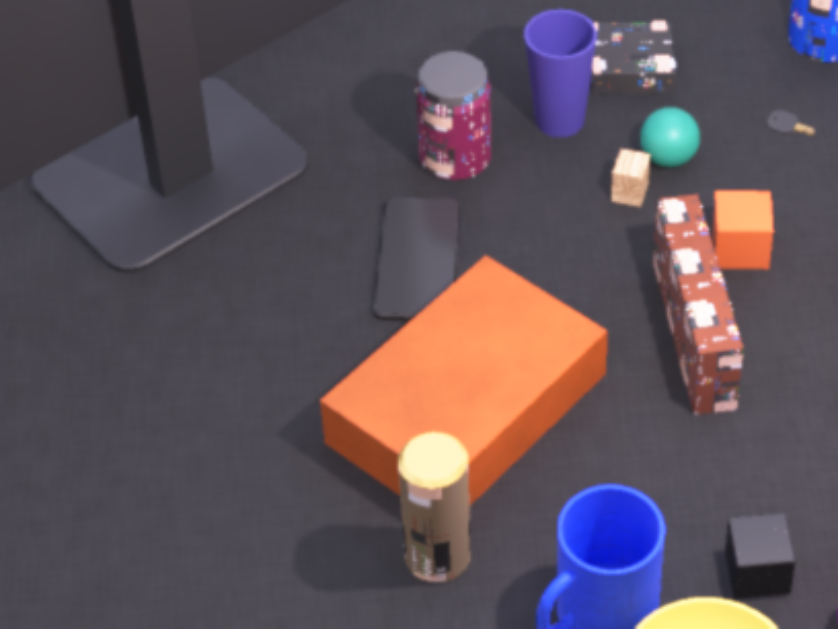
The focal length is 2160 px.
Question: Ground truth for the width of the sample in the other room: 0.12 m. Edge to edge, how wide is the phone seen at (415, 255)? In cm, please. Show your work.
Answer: Distance from the camera ≈ 197.4 cm
Edge pixels: (381, 255), (456, 263)
Span in pixels = sqrt((456 - 381)^2 + (263 - 255)^2) = 75 px
Real span = distance from the camera * span in pixels / focal length = 197.4 * 75 / 2160 = 6.9 cm
